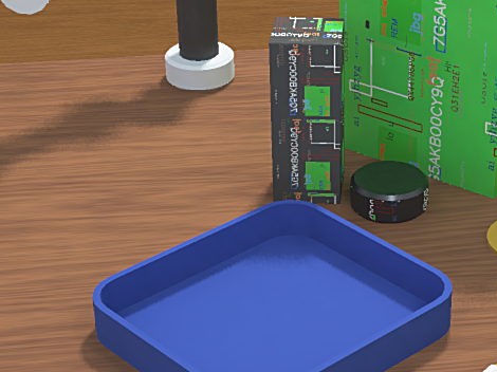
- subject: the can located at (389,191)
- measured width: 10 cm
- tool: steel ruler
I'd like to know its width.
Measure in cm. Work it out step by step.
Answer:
True size ≈ 10.0 cm (from the question)
Answer: 10.0 cm
